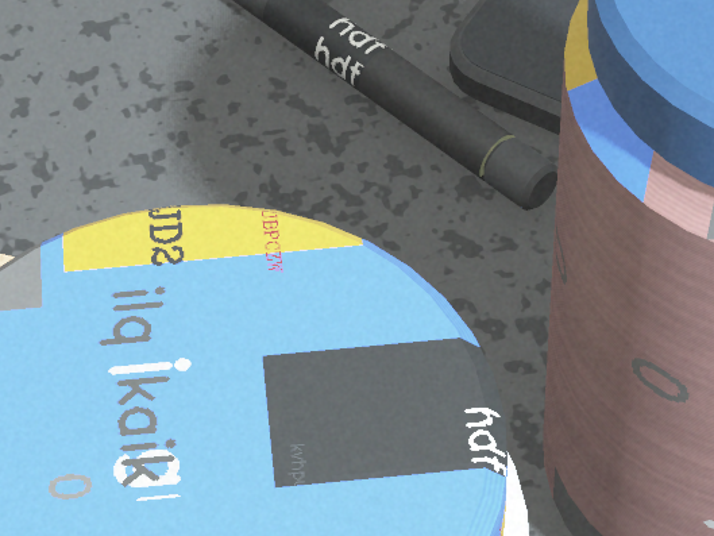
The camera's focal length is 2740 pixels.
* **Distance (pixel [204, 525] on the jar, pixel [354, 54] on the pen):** 9.5 inches
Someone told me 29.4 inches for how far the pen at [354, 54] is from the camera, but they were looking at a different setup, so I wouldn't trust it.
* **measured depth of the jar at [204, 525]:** 10.6 inches
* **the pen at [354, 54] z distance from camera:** 19.7 inches
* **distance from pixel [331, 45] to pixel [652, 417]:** 5.3 inches
